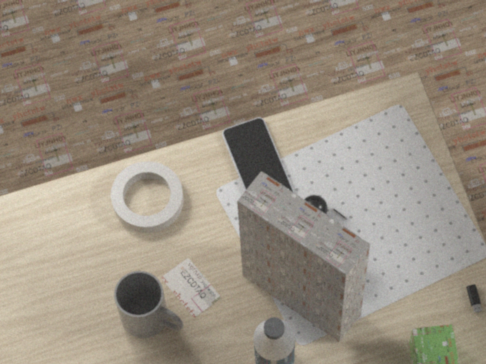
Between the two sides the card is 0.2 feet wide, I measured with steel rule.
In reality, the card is 0.2 feet wide.
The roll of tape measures 0.4 feet across.
